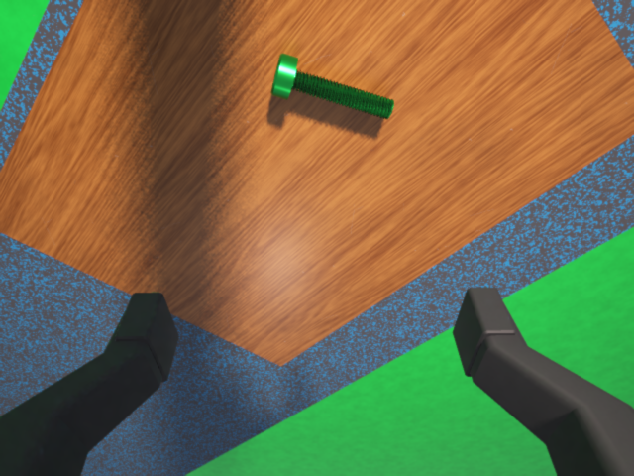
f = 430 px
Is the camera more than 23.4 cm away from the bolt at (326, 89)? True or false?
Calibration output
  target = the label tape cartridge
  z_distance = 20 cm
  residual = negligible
true
